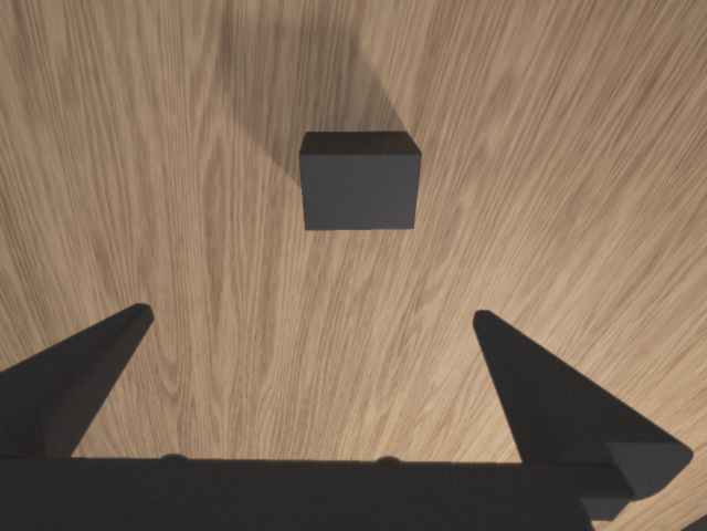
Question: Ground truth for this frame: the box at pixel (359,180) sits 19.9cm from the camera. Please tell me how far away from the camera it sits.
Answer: 19.9cm

